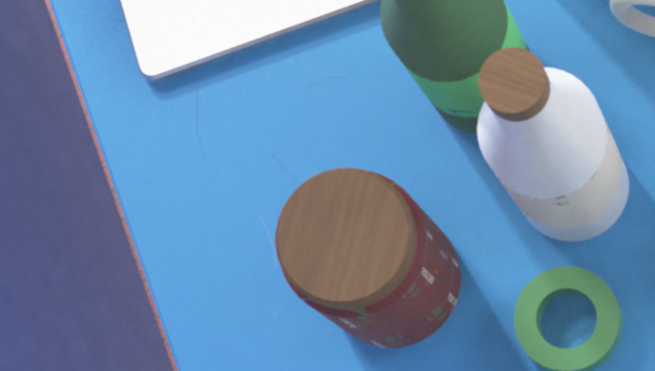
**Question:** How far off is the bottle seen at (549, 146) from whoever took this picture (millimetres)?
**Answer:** Somewhere near 1102 mm.

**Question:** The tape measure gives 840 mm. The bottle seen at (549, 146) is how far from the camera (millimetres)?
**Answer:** It's 840 mm away.

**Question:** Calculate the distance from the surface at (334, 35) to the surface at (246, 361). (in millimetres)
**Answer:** I get 142 mm.

